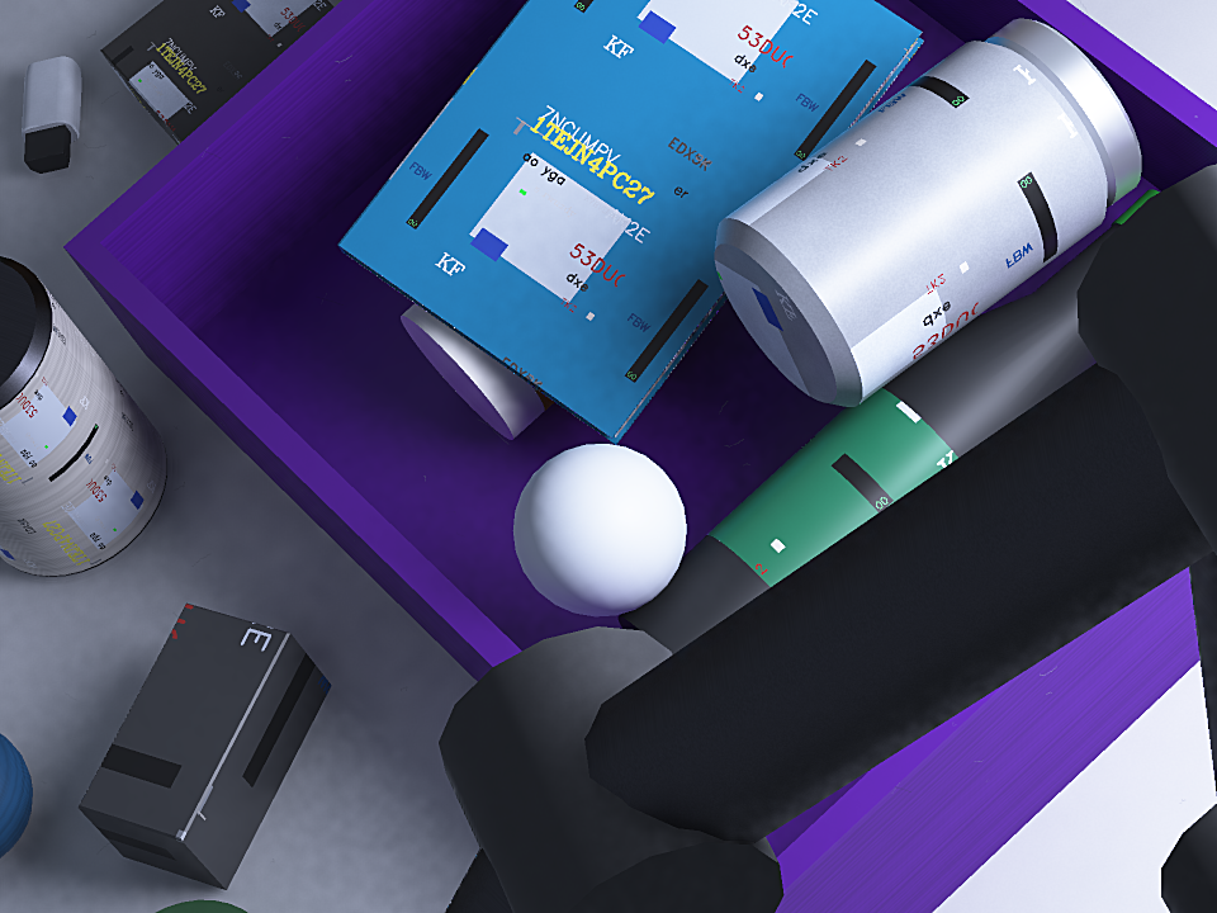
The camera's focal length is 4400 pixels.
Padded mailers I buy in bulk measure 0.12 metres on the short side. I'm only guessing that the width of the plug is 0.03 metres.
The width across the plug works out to 0.02 metres.
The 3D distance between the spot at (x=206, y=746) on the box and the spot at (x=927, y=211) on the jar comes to 0.31 metres.
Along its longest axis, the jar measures 0.14 metres.
